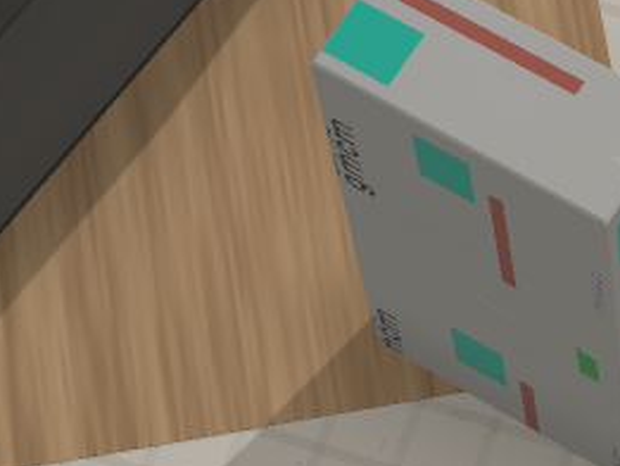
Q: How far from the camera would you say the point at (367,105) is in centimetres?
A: 97.3 cm.
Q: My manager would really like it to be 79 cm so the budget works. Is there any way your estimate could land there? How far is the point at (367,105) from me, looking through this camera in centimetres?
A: 97.3 cm.
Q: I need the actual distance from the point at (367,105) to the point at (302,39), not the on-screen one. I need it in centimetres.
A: 19.5 cm.
